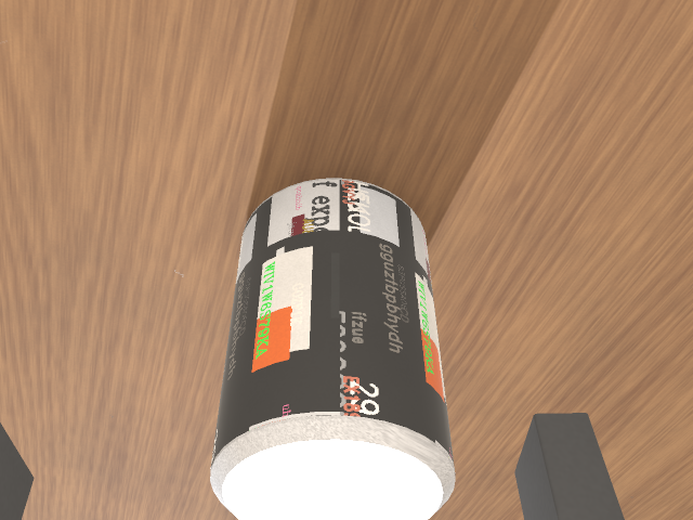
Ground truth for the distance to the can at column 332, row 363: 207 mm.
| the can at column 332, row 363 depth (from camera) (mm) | 207 |
